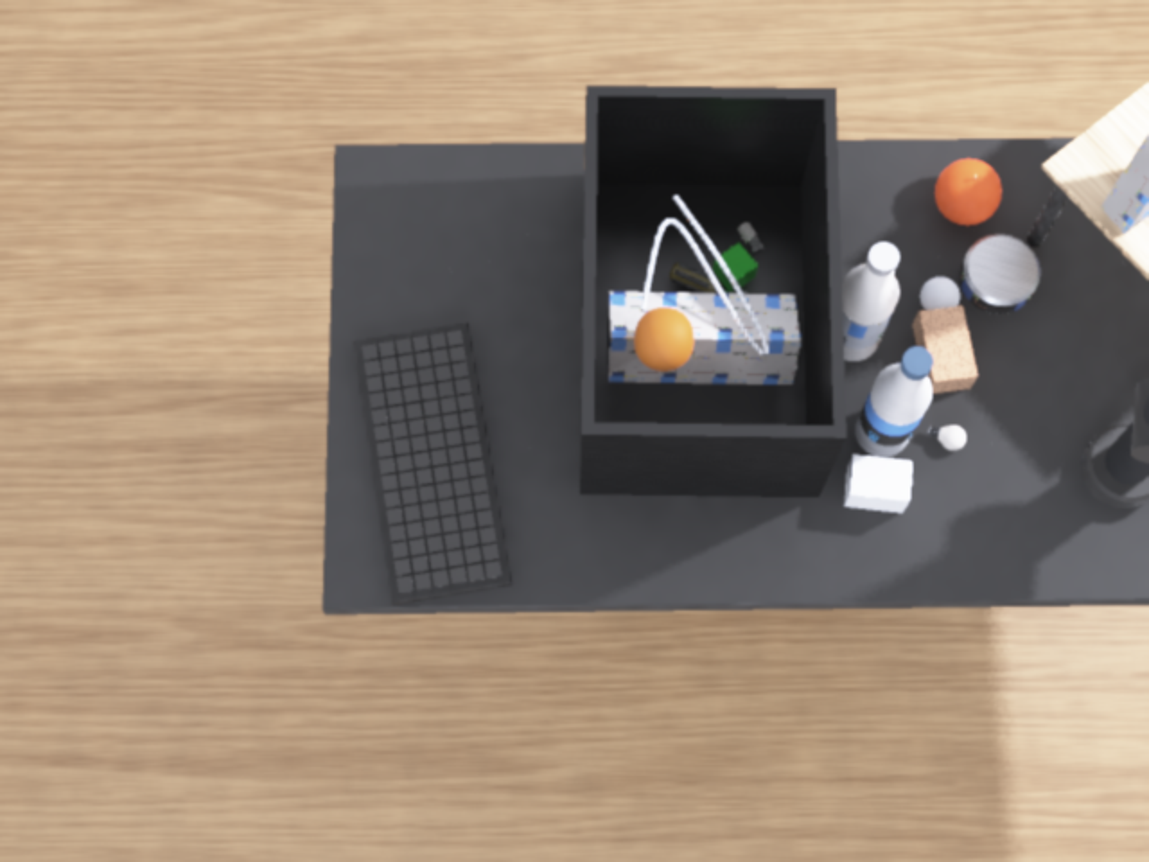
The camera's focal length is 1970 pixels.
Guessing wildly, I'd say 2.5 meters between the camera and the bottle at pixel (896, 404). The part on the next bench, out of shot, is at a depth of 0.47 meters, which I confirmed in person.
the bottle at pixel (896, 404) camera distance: 2 meters
